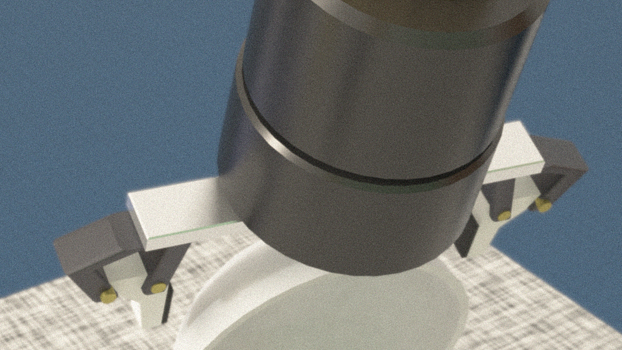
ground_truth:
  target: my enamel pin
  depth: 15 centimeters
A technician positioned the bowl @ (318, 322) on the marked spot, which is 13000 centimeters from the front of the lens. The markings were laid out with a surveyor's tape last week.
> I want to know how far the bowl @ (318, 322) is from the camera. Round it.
About 58 centimeters, going by the photo. Is 13000 centimeters a typo?
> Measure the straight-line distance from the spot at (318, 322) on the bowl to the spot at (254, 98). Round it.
Approximately 15 centimeters
